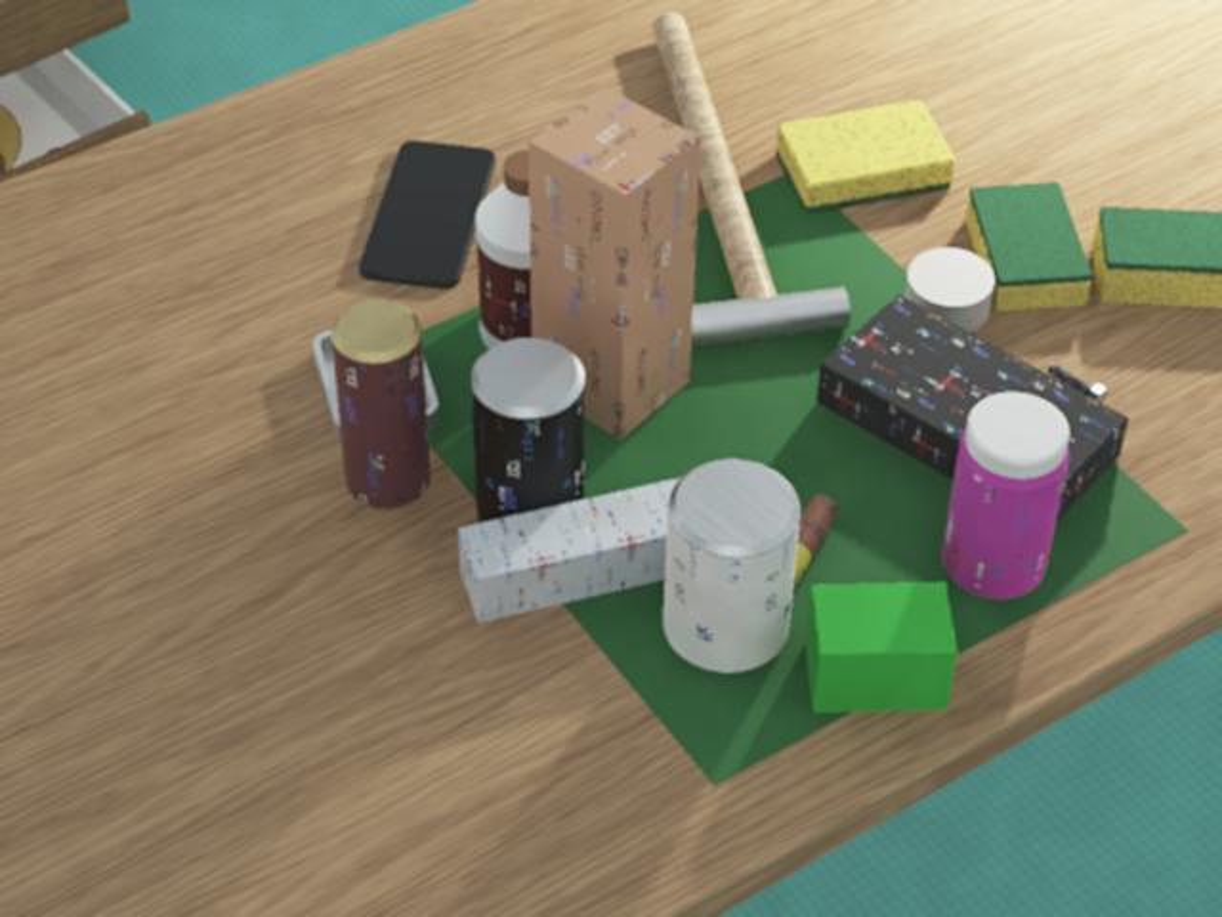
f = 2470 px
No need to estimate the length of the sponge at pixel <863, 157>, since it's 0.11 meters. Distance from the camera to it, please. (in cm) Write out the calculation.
Physical span = 11.0 cm (from the question)
Edge pixels: (785, 171), (944, 142)
Span in the image = sqrt((944 - 785)^2 + (171 - 142)^2) = 162 px
Depth = focal length * physical span / span in the image = 2470 * 11.0 / 162 = 167.7 cm
